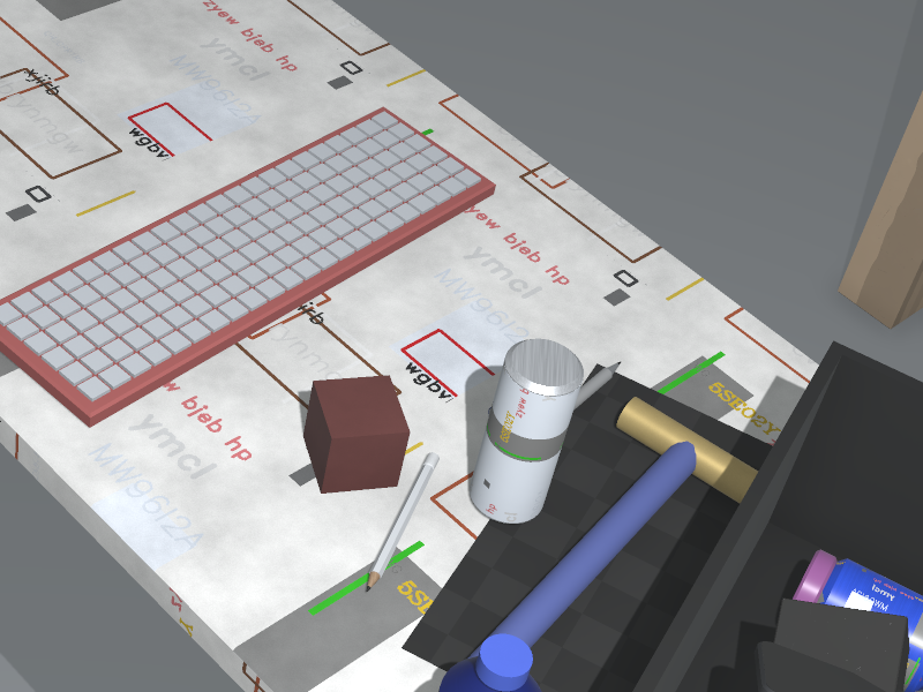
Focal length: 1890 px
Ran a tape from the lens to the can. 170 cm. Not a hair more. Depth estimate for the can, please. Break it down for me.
Depth = 170.0 cm, as given
So the depth is 170.0 cm.
